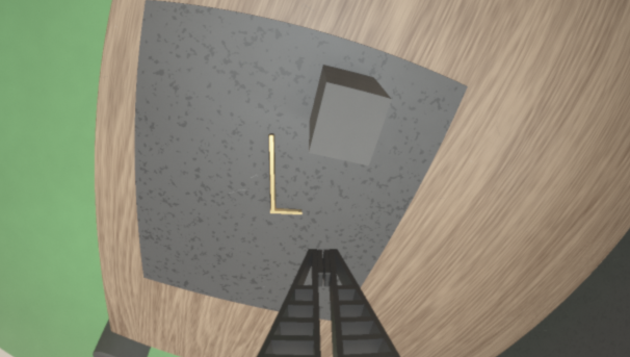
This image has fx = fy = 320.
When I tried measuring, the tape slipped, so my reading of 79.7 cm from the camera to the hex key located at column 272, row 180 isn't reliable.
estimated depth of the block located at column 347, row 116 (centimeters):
14.7
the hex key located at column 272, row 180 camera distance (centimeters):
21.4
